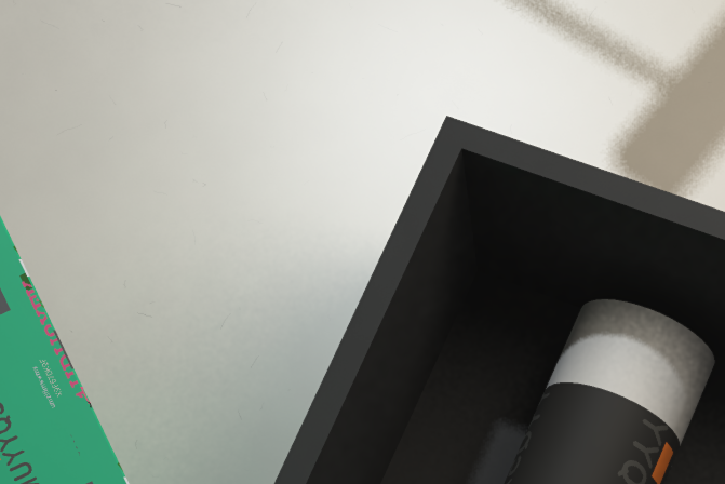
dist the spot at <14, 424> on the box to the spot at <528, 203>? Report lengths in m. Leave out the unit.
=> 0.26
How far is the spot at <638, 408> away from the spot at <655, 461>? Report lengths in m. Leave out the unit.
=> 0.02
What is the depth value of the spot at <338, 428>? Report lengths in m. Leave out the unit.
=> 1.42
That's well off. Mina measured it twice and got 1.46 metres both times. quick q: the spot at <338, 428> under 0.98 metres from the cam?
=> No.
